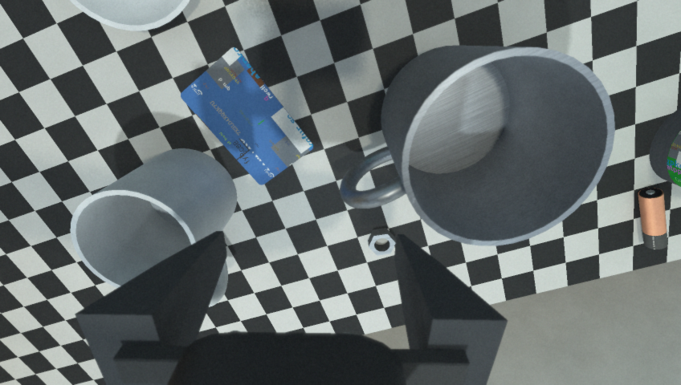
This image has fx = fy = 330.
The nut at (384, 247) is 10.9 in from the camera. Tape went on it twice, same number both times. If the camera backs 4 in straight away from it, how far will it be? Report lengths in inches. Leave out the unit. 14.9
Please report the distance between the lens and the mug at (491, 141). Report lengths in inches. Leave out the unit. 9.4
